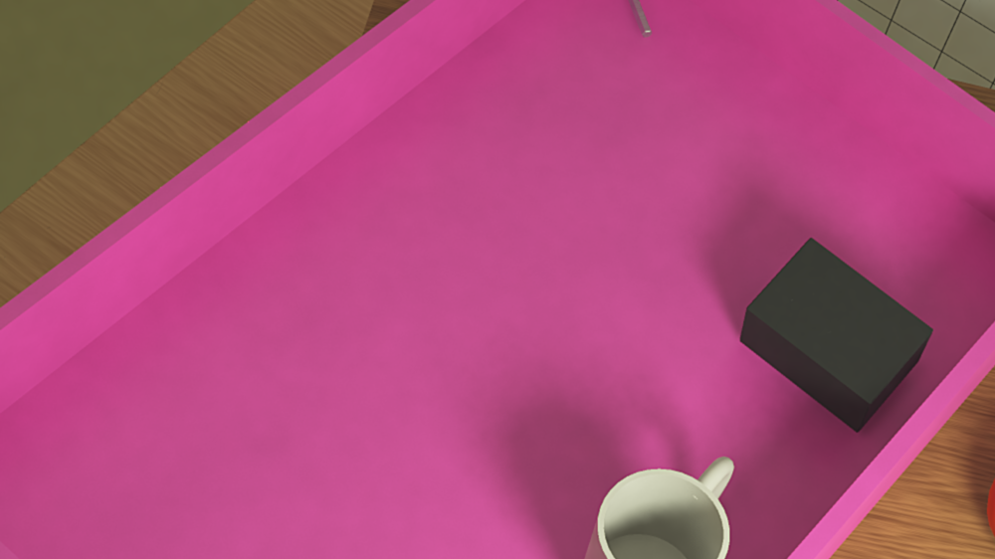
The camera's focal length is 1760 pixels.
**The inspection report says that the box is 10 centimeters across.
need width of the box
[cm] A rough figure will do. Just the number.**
10

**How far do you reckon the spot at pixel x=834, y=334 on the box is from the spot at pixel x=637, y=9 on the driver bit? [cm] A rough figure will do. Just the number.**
31

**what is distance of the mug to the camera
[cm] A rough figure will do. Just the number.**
104

